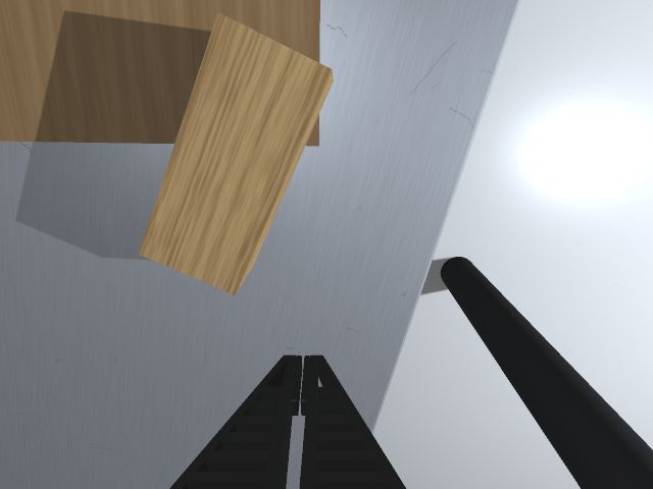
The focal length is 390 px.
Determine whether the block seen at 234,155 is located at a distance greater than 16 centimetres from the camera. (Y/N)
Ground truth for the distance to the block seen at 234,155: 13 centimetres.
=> N
